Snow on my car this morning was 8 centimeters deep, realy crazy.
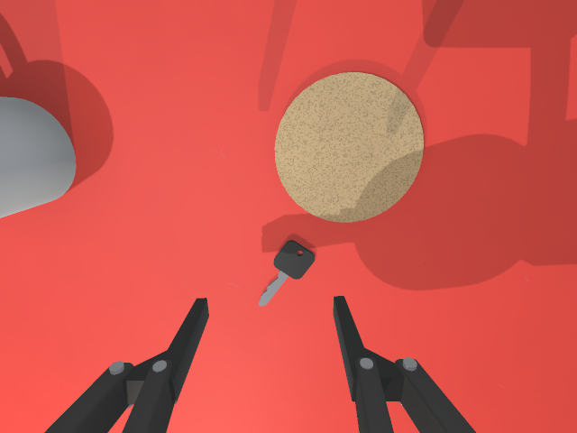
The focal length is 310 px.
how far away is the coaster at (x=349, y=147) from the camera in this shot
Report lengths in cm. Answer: 17.8
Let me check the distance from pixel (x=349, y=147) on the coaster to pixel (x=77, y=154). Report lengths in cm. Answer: 16.7
